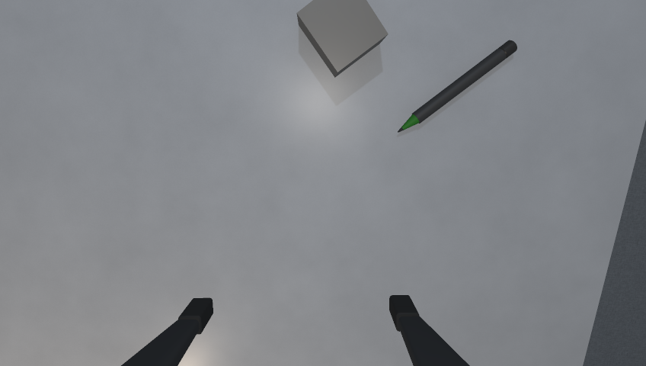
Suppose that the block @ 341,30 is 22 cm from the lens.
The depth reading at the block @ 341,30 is 22 cm.
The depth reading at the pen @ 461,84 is 24.7 cm.
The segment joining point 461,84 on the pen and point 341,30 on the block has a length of 9.6 cm.
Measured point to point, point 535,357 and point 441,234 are 14.6 cm apart.
